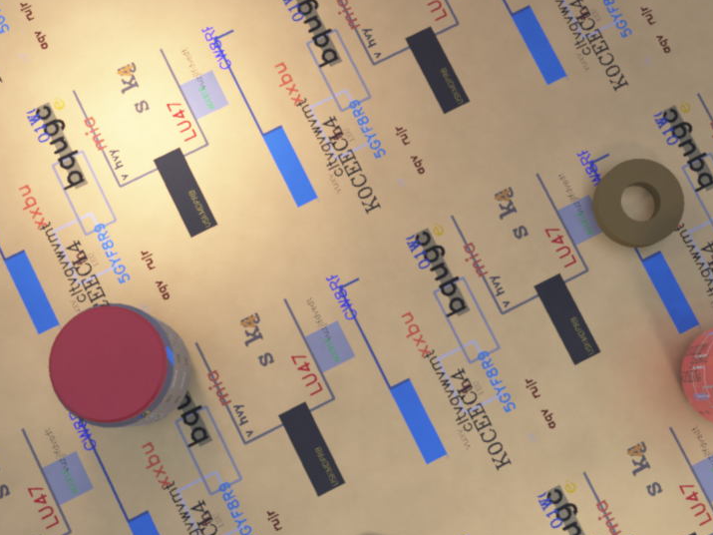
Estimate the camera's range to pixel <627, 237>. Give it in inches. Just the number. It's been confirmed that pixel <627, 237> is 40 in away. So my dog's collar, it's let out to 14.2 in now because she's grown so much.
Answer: 40
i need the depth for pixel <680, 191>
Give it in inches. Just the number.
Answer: 40.2
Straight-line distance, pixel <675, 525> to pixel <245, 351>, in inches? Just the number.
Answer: 14.7
